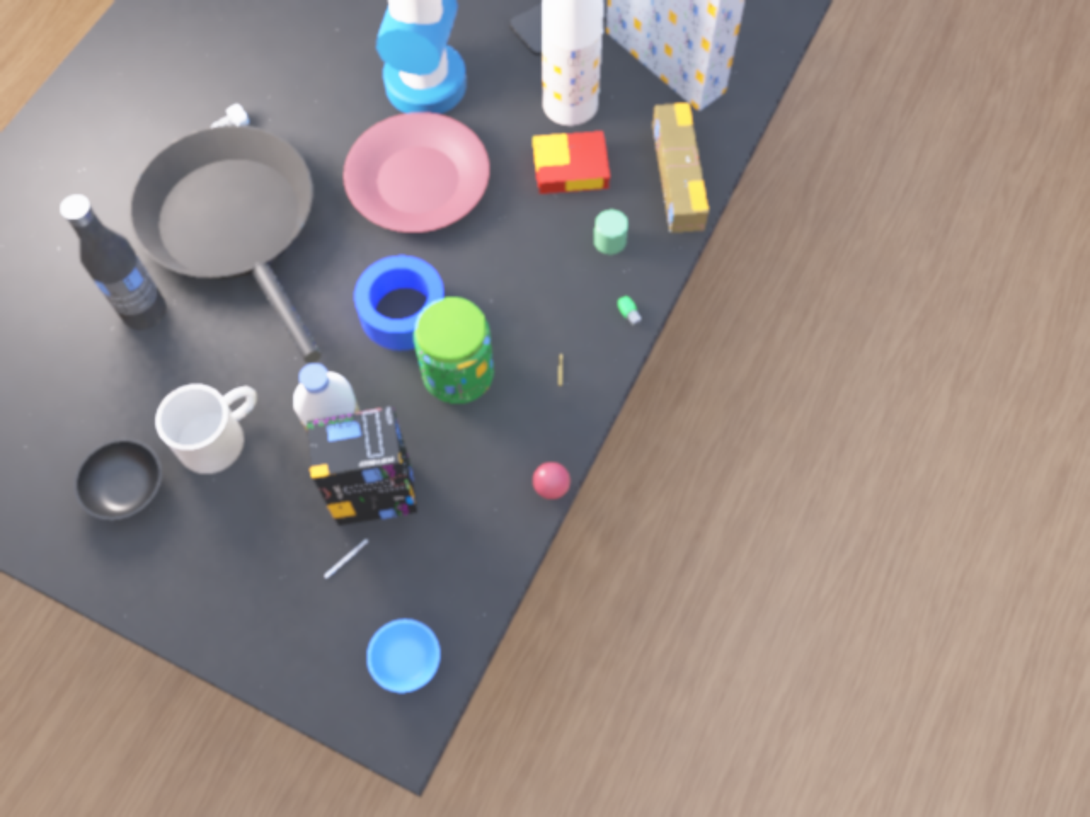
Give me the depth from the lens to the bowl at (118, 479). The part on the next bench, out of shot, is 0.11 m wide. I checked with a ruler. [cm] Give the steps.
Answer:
Actual span ≈ 9.8 cm
Opposite edges: (75, 479), (160, 479)
Span in the image = 160 - 75 = 85 px
Focal length ≈ 1120 px
Depth = focal length × actual span / span in the image = 1120 × 9.8 / 85 = 129.1 cm
